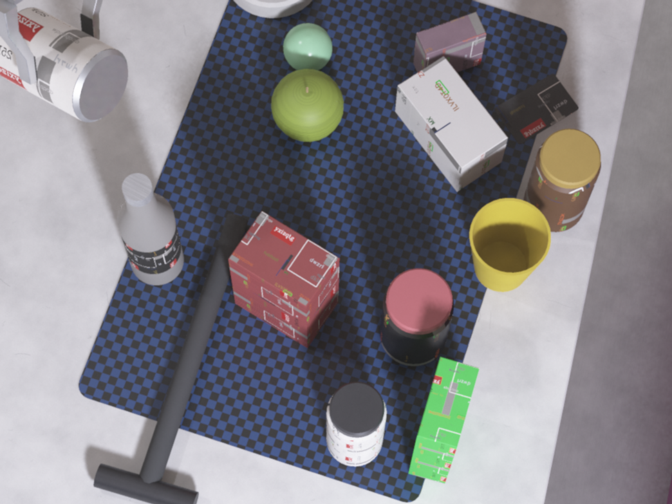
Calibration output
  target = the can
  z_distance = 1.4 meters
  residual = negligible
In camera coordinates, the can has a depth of 1.4 meters.
